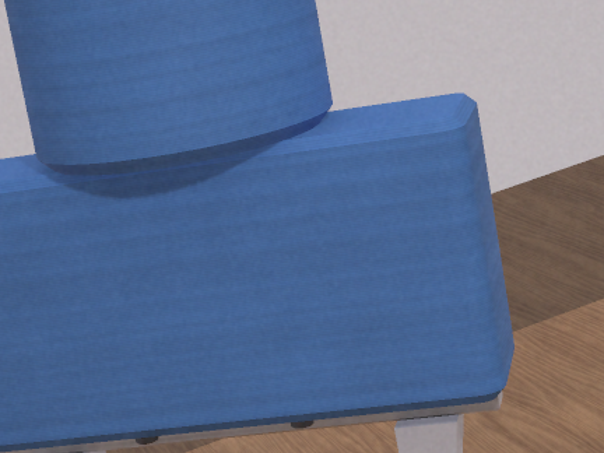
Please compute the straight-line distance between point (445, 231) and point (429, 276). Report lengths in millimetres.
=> Around 10 millimetres.
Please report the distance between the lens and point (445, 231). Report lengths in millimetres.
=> Around 335 millimetres.
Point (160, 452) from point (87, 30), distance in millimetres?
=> Around 3343 millimetres.
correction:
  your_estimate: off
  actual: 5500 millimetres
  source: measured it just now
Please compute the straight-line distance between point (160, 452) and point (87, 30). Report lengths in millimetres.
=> 5500 millimetres.
